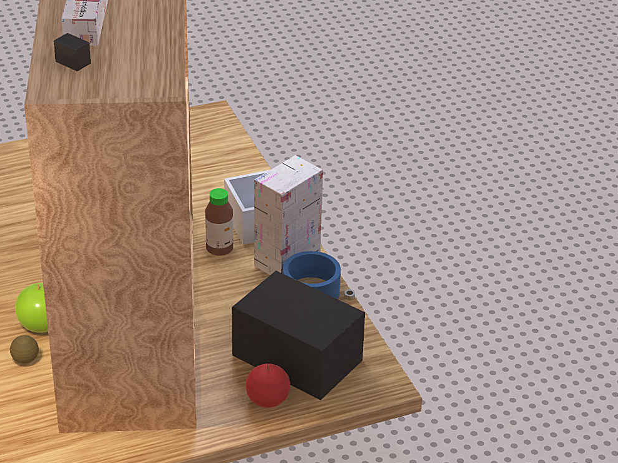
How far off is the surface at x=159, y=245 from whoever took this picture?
2.04 m
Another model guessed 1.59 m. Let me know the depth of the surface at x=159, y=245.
2.04 m
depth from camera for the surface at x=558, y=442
3.34 m
